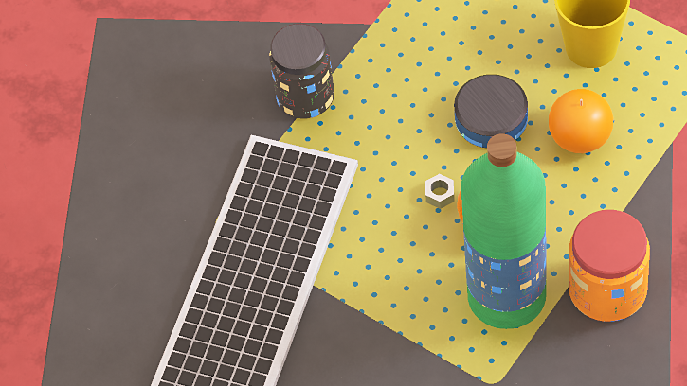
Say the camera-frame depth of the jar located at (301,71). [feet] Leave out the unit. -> 9.7
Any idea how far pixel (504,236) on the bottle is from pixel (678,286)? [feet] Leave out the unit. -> 4.1
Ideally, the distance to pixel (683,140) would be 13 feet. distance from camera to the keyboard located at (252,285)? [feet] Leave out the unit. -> 9.5
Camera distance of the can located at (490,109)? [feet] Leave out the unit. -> 9.8
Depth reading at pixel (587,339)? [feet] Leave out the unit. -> 9.4
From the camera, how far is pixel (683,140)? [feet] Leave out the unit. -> 13.2
